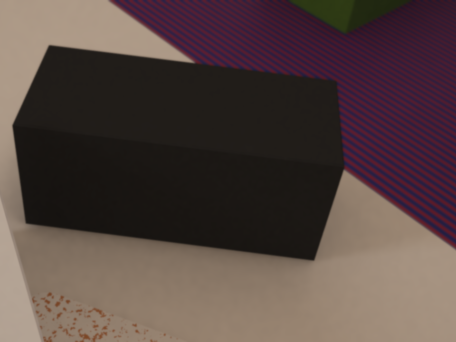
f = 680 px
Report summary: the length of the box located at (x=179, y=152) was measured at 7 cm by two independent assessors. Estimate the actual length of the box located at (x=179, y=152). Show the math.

Actual size = 7.0 cm (given)
So the length is 7.0 cm.
